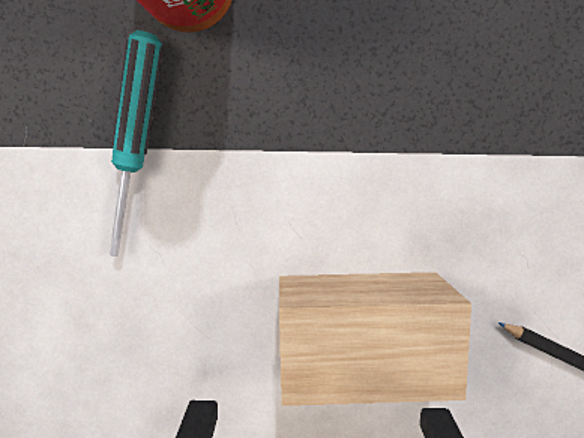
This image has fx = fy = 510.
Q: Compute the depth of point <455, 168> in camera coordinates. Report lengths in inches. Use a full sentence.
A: The range from the camera to point <455, 168> is 10.9in.
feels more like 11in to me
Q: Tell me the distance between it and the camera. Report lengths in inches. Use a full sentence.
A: Point <455, 168> has a depth from the camera of 10.9in.
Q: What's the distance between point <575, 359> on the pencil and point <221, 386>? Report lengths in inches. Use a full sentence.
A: From point <575, 359> on the pencil to point <221, 386> it is 8.1in.
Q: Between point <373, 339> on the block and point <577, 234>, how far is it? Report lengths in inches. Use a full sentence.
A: From point <373, 339> on the block to point <577, 234> it is 5.6in.
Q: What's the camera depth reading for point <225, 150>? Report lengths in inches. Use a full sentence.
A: Relative to the camera, point <225, 150> sits at a depth of 10.7in.
